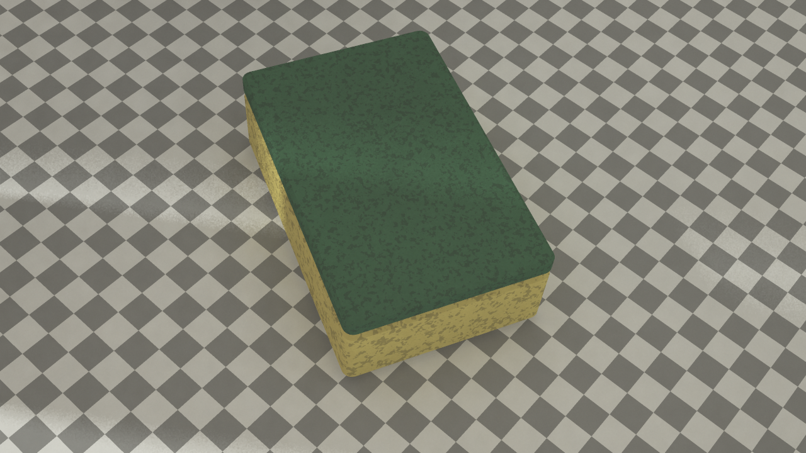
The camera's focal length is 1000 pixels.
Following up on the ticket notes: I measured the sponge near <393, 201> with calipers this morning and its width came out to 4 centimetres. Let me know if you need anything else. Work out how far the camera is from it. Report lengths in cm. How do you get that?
True size = 4.0 cm (your figure)
Endpoints: (287, 236), (495, 152)
Size in pixels = √((495 − 287)² + (236 − 152)²) = 224 px
Distance from the camera = focal length × true size / size in pixels = 1000 × 4.0 / 224 = 17.9 cm
